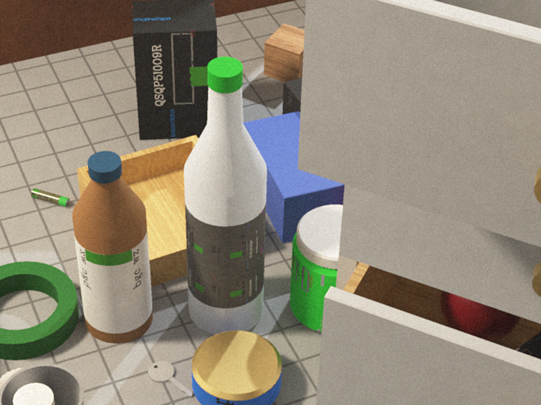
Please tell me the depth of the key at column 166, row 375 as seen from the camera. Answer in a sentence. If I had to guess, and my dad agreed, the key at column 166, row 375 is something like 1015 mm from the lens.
In camera coordinates, the key at column 166, row 375 has a depth of 1141 mm.
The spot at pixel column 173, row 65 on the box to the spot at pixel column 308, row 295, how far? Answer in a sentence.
In the real scene, the spot at pixel column 173, row 65 on the box and the spot at pixel column 308, row 295 are separated by 339 mm, point to point.
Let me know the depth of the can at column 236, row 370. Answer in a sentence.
The can at column 236, row 370 is at a depth of 1107 mm.
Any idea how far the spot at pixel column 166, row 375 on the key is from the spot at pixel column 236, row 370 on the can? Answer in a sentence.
A string stretched from the spot at pixel column 166, row 375 on the key to the spot at pixel column 236, row 370 on the can would measure 77 mm.
